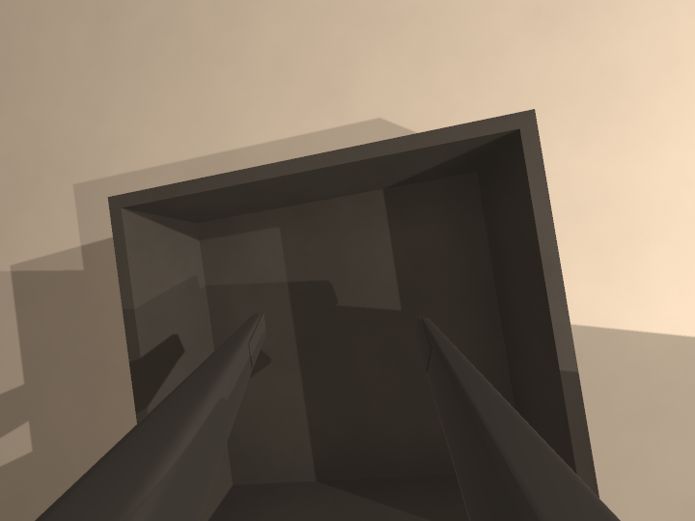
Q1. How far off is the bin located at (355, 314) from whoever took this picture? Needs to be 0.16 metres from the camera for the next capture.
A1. about 0.203 metres

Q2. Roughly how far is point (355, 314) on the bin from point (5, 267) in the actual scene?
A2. about 0.303 metres

